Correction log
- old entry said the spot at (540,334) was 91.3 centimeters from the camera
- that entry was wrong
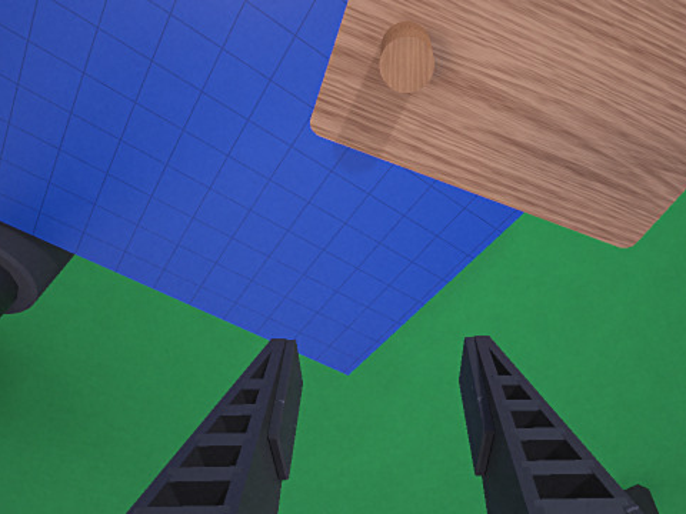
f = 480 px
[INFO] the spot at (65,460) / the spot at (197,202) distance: 232.3 centimeters
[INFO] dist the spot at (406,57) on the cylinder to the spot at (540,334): 141.6 centimeters
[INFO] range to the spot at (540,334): 150.1 centimeters
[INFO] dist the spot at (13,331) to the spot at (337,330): 162.8 centimeters
